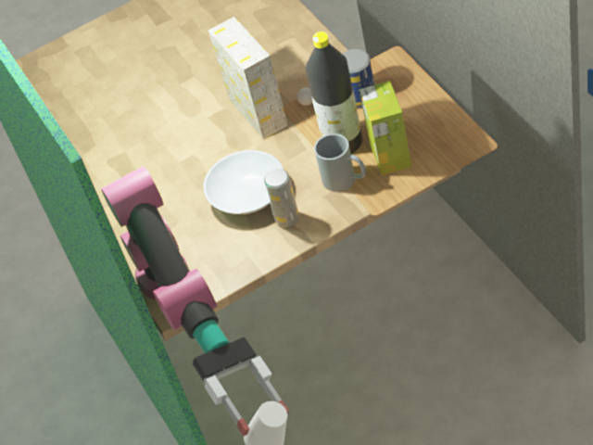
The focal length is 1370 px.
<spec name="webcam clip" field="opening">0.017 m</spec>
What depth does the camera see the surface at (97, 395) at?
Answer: 3.83 m
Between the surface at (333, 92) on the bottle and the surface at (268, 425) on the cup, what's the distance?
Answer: 0.77 m
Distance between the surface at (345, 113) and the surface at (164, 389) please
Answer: 0.76 m
